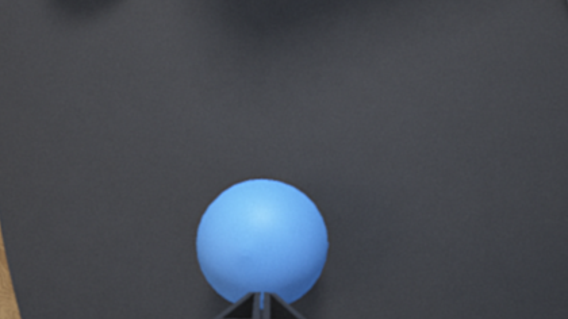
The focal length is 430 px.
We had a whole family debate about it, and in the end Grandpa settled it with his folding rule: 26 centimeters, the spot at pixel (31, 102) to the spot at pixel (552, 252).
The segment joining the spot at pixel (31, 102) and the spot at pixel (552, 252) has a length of 26 centimeters.
